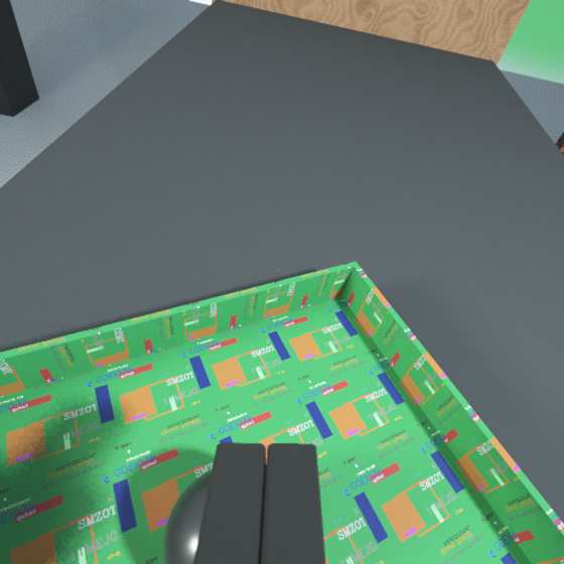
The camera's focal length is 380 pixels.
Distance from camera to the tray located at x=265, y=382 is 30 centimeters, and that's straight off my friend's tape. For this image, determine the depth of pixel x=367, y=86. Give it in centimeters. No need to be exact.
About 78 centimeters

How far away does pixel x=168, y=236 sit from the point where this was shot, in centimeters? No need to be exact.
About 40 centimeters

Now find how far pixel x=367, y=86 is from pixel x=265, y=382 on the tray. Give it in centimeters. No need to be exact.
About 70 centimeters

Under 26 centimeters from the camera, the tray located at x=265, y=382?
No

